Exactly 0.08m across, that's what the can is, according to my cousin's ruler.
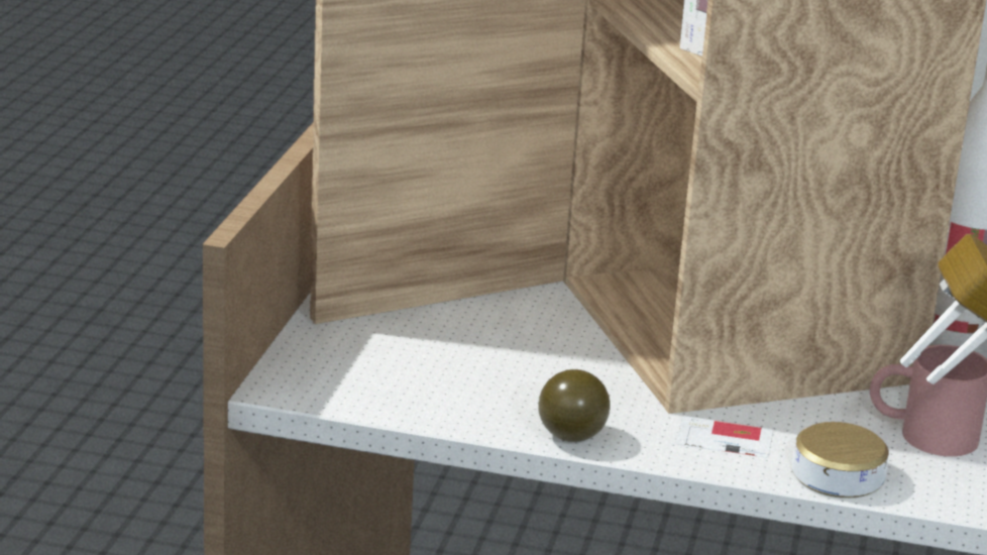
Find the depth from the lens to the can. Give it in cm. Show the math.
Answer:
Real span ≈ 8.0 cm (from the question)
Edge pixels: (793, 453), (886, 466)
Span in the image = √((886 − 793)² + (466 − 453)²) = 94 px
Focal length ≈ 2100 px
Depth = focal length × real span ÷ span in the image = 2100 × 8.0 ÷ 94 = 178.7 cm
